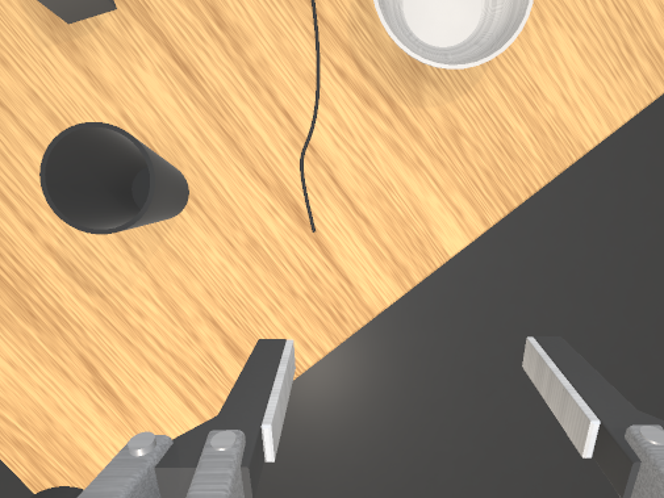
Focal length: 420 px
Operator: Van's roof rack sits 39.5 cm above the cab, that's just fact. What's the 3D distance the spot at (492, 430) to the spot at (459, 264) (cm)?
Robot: 53.2
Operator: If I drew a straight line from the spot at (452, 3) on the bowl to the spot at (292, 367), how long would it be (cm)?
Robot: 33.7
